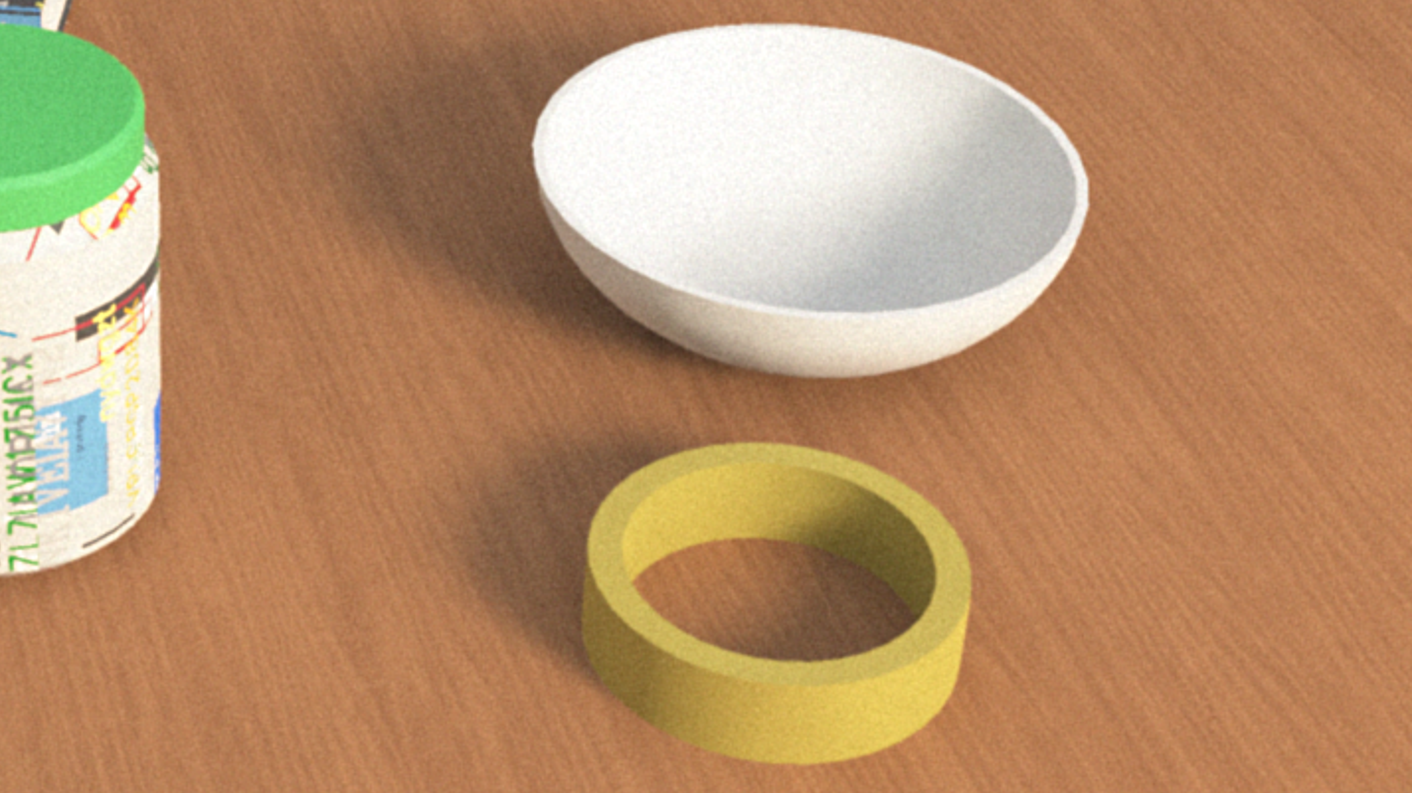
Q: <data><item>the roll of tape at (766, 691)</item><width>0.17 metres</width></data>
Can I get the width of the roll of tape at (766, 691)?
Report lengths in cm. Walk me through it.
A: True size = 17.0 cm (from the question)
Answer: 17.0 cm
